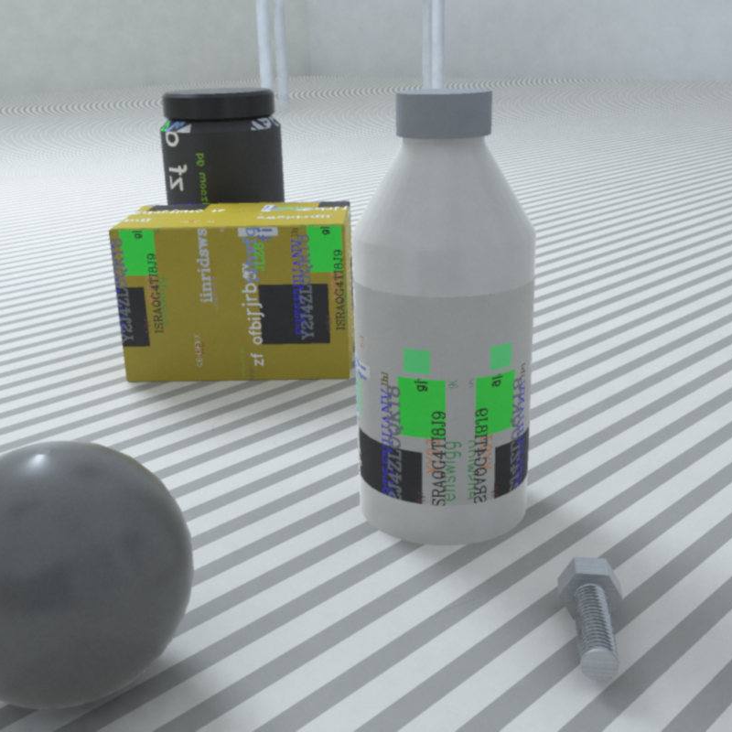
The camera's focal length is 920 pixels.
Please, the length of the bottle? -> 14.5 cm
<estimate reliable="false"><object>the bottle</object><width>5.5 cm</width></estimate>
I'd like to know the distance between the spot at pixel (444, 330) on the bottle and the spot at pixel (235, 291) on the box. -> 18.6 cm
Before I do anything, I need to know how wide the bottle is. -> 5.7 cm
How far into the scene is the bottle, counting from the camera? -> 28.2 cm
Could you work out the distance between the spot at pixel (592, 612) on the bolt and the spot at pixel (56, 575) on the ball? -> 13.9 cm
